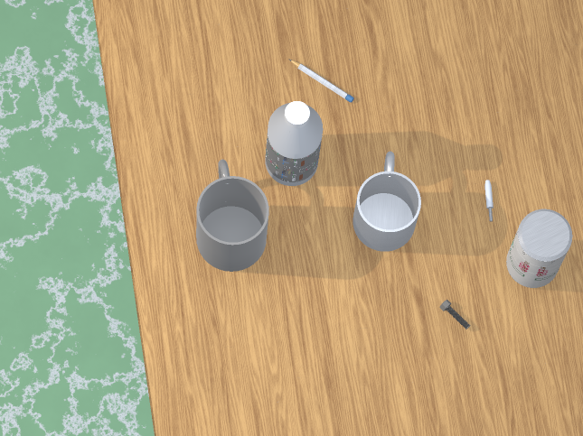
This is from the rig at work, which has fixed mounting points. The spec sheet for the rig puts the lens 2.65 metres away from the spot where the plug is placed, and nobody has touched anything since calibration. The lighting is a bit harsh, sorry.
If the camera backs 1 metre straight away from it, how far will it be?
3.65 metres.

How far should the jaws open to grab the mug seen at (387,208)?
0.07 metres.

